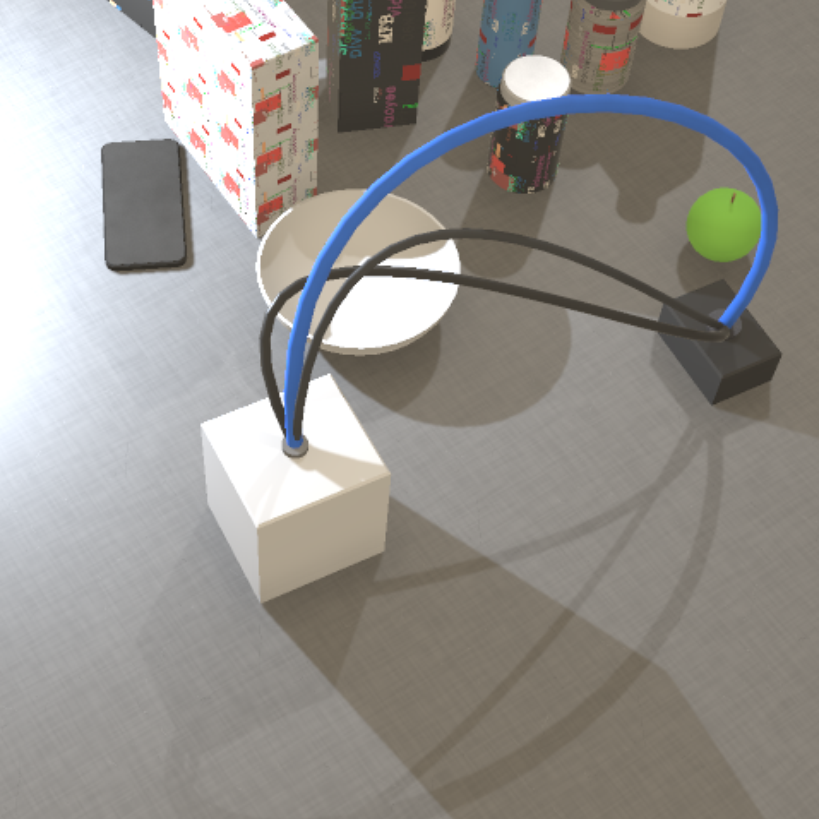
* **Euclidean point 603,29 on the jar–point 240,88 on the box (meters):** 0.37
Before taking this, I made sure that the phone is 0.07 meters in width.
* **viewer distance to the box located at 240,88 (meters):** 1.31
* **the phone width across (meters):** 0.07
